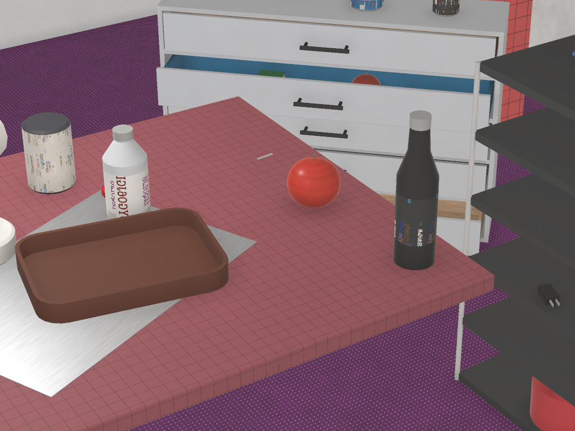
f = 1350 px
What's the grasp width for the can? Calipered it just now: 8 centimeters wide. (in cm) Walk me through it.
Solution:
Real size = 8.0 cm (as stated)
Answer: 8.0 cm
